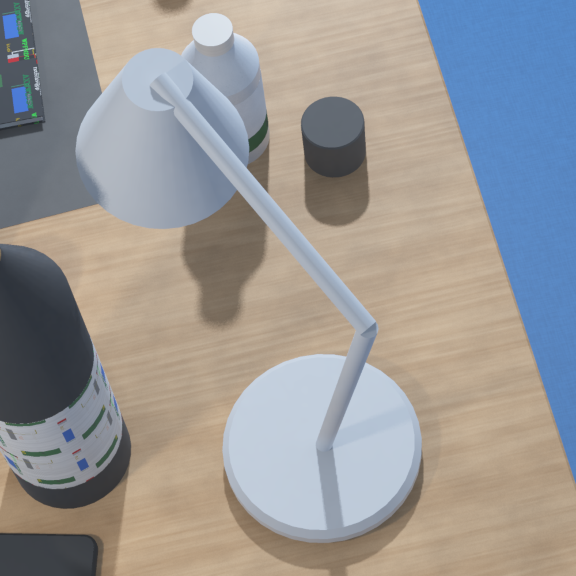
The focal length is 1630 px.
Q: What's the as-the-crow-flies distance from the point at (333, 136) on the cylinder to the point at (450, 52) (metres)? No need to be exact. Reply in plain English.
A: It's about 1.2 meters.
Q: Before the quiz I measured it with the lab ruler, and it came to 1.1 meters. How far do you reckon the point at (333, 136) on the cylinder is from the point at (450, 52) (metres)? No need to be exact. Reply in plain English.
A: I'll go with the given 1.1 meters.
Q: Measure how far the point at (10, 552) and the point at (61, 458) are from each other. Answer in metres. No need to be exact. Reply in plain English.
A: Straight line: 0.09 meters.
